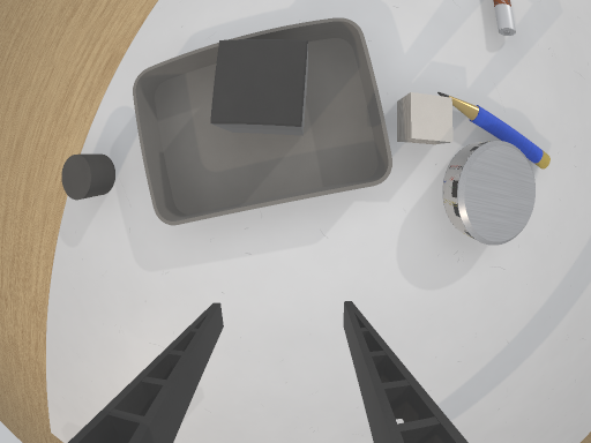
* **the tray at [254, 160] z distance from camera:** 225 mm
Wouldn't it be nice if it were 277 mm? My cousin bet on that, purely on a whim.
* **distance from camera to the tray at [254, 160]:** 225 mm
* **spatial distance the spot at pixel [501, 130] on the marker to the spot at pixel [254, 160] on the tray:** 211 mm
